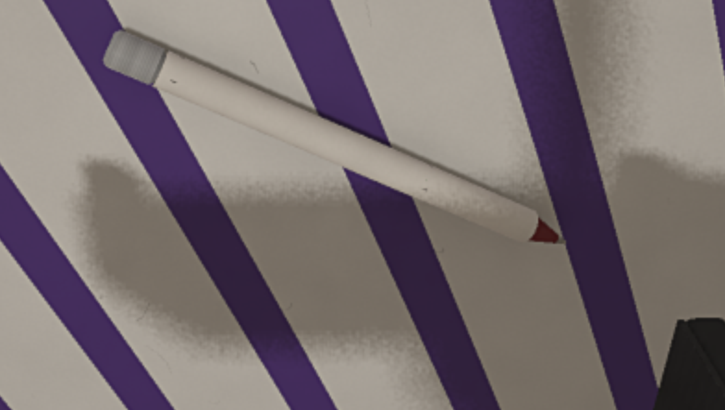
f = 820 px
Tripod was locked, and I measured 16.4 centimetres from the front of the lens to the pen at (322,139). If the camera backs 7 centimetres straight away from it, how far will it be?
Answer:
23.4 centimetres
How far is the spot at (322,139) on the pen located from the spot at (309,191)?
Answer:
1.9 centimetres
